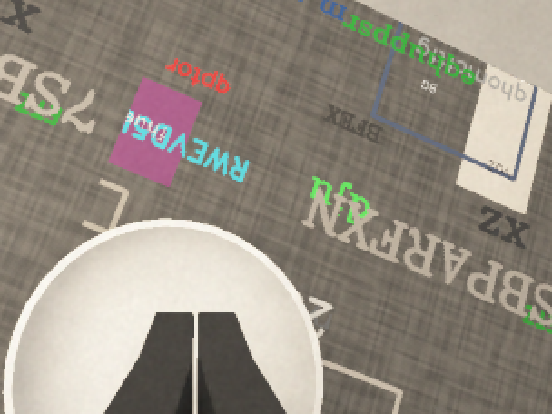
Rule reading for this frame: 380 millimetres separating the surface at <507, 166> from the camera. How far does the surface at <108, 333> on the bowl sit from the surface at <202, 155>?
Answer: 96 millimetres.
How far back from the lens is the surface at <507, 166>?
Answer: 380 millimetres.
